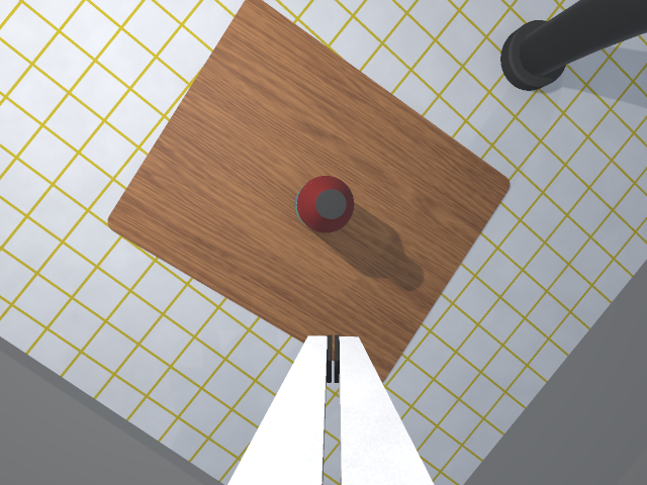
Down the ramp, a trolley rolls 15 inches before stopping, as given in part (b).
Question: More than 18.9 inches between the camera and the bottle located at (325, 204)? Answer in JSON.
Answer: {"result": false}

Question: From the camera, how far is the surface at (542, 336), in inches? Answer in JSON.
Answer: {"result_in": 23.7}

